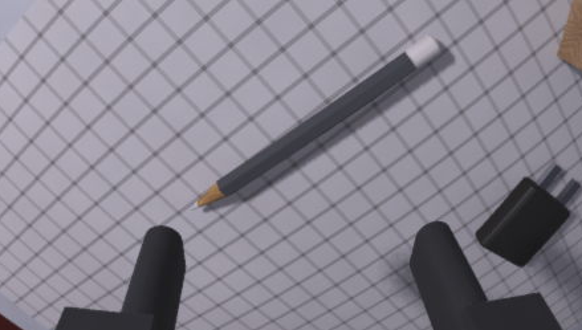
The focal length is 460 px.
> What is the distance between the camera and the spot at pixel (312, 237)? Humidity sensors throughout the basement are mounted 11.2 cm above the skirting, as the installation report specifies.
I'd estimate 23.6 cm.
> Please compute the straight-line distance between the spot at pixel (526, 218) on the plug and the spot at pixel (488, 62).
The distance is about 8.9 cm.
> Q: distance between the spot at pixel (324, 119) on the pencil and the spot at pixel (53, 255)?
I get 17.3 cm.
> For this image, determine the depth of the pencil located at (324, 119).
Somewhere near 19.3 cm.
